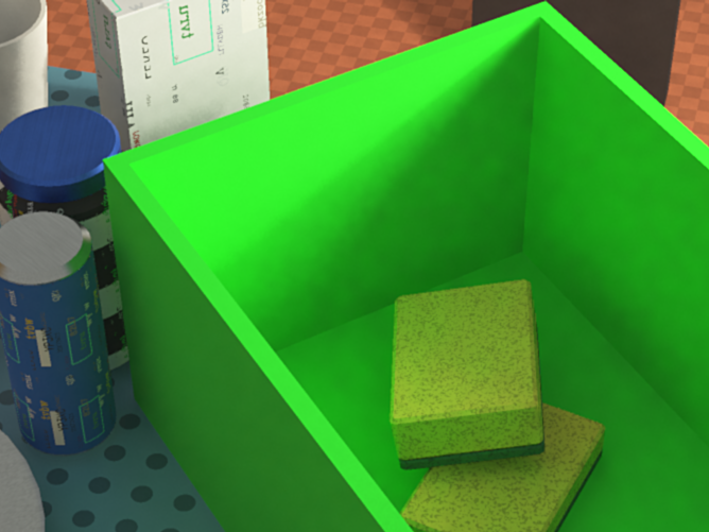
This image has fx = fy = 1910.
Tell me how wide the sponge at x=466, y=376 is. 7.6 cm
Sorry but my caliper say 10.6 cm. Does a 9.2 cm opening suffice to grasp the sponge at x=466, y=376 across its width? nope
